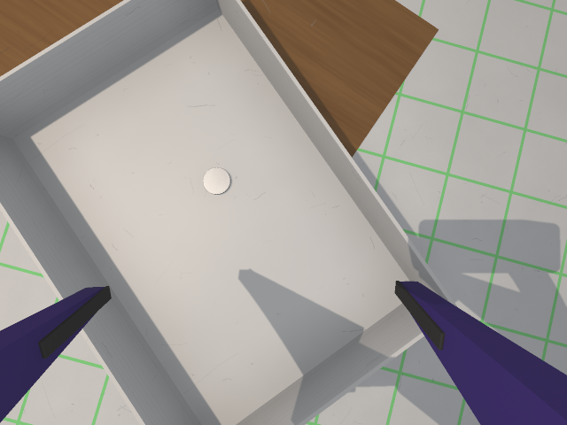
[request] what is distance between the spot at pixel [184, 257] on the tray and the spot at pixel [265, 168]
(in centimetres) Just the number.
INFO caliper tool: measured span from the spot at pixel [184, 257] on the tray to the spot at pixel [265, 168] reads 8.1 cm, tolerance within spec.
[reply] 8.1
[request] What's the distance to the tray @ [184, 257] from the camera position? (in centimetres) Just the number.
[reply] 18.3
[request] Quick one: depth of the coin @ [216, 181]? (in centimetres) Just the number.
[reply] 18.5
